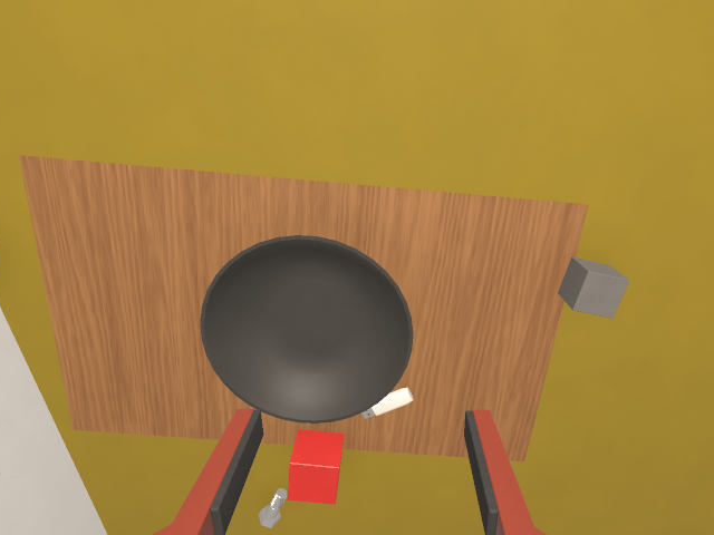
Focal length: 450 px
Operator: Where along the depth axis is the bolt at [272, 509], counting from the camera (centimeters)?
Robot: 45.4 centimeters.
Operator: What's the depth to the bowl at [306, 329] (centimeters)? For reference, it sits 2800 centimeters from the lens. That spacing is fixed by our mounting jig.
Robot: That 2800 centimeters doesn't fit this picture. I'd estimate 39.1 centimeters.
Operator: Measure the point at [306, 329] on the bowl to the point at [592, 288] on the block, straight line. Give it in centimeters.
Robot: 23.4 centimeters or so.
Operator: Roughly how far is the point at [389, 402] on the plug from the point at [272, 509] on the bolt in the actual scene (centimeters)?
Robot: Around 17.1 centimeters.
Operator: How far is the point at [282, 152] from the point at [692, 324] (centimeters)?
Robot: The distance is about 37.3 centimeters.
